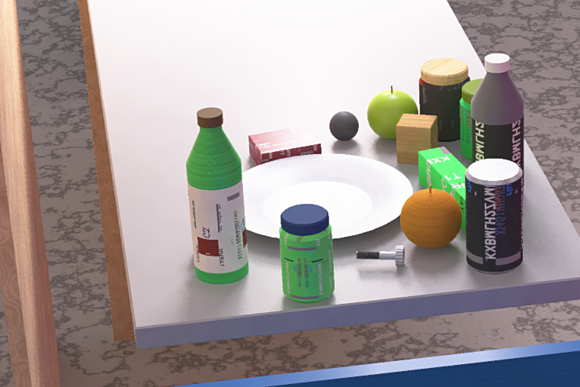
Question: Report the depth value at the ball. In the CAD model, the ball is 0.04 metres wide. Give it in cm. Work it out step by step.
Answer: Physical span ≈ 4.0 cm (as stated)
Edges: (329, 125), (358, 125)
Apparent span = 358 - 329 = 29 px
Focal length ≈ 2130 px
Depth = focal length · physical span / apparent span = 2130 · 4.0 / 29 = 293.8 cm
